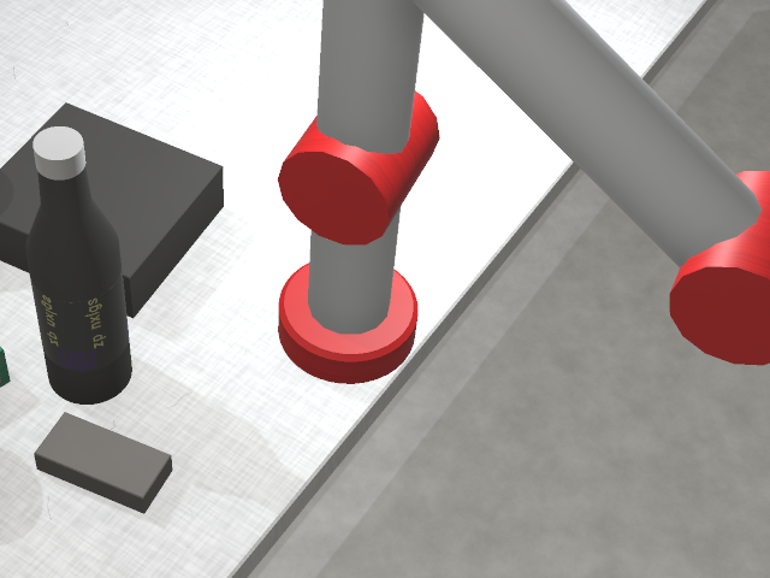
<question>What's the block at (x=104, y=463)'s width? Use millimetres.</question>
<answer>Edge to edge, the block at (x=104, y=463) spans 43 mm.</answer>
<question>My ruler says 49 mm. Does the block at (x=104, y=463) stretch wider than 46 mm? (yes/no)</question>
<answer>yes</answer>
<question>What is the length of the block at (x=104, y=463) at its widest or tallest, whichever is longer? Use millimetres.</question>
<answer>The overall length of the block at (x=104, y=463) works out to 100 mm.</answer>
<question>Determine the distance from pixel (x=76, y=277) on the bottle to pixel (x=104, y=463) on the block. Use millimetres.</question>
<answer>The vector from pixel (x=76, y=277) on the bottle to pixel (x=104, y=463) on the block has a length of 156 mm.</answer>
